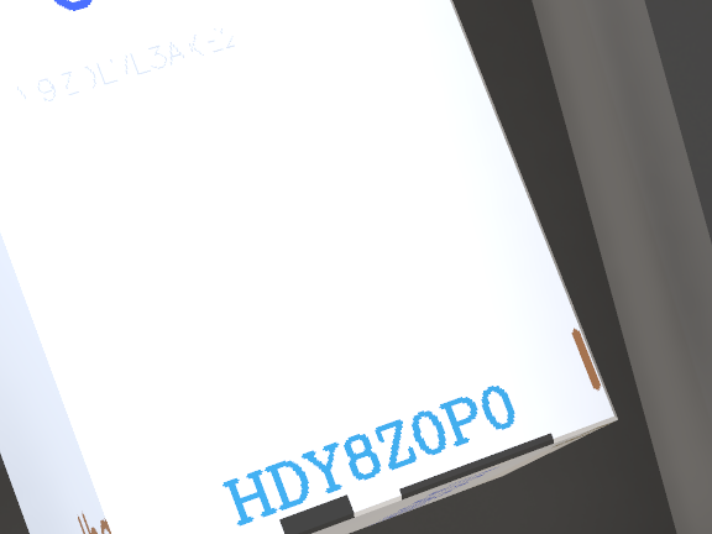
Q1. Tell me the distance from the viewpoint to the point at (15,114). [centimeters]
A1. 47.9 centimetres

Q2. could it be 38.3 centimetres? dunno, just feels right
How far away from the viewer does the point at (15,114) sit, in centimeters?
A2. 47.9 centimetres

